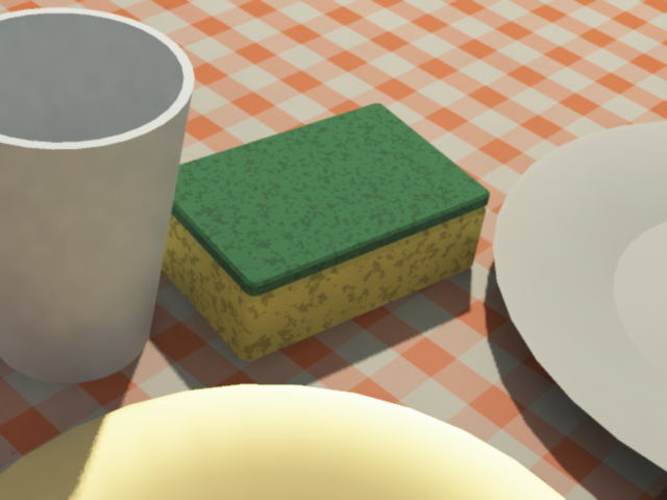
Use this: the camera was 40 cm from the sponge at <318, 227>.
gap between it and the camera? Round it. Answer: 40 cm
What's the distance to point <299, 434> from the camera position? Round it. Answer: About 36 cm
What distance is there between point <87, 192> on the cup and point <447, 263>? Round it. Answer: About 16 cm
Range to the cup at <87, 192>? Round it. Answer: About 32 cm
